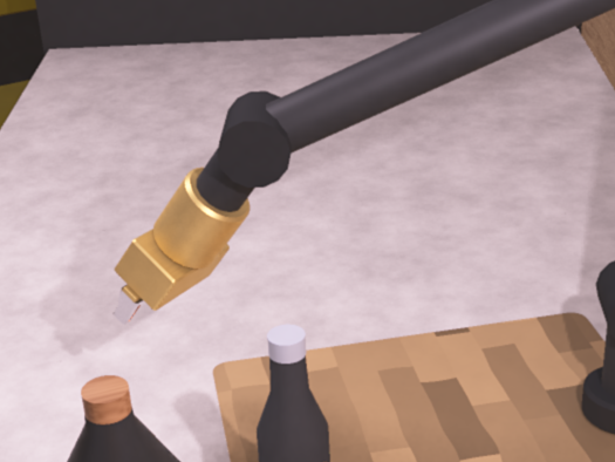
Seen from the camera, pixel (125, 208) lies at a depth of 64.2 inches.
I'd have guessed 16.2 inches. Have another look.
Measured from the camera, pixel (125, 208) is 64.2 inches away.
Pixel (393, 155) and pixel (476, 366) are 22.1 inches apart.
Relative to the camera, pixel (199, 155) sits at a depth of 70 inches.
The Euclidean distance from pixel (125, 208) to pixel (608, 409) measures 30.6 inches.
